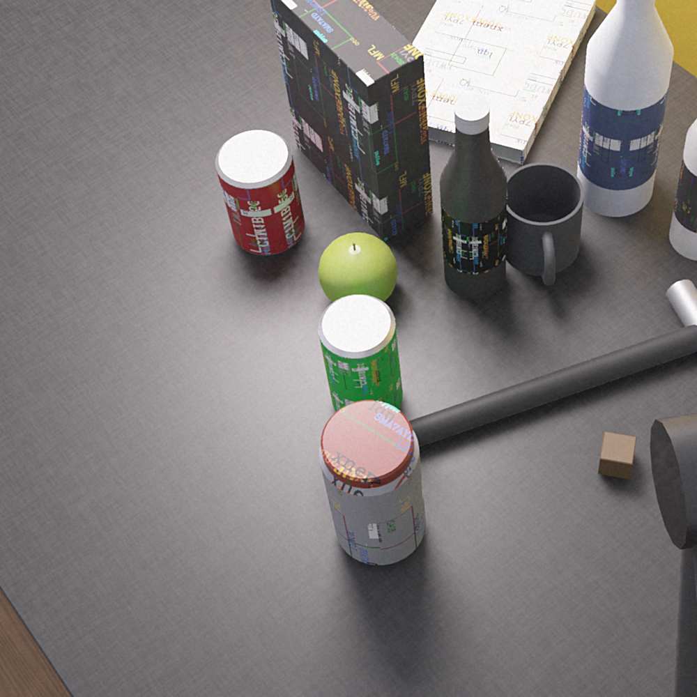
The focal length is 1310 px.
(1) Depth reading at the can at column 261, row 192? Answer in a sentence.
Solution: Measured from the camera, the can at column 261, row 192 is 1.233m away.
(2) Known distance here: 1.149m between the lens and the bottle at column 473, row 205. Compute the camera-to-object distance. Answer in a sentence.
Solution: The range from the camera to the bottle at column 473, row 205 is 1.149m.
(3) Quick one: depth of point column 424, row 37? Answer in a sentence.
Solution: The distance from the camera to point column 424, row 37 is 1.439m.
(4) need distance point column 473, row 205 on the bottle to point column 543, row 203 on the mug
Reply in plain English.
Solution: Straight-line distance, point column 473, row 205 on the bottle to point column 543, row 203 on the mug: 0.17m.
